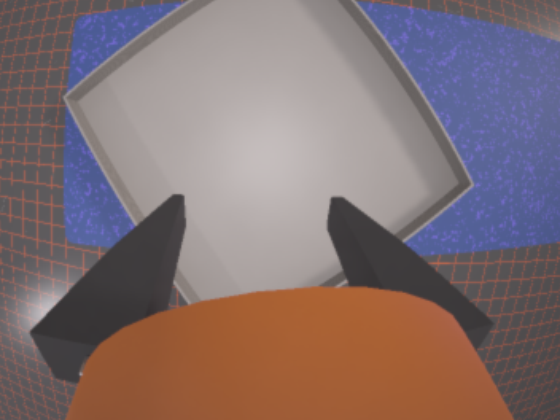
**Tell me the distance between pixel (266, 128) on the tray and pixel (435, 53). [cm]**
18.4 centimeters

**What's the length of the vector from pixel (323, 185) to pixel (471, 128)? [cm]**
16.3 centimeters

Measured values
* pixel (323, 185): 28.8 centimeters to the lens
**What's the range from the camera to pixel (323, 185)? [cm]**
28.8 centimeters

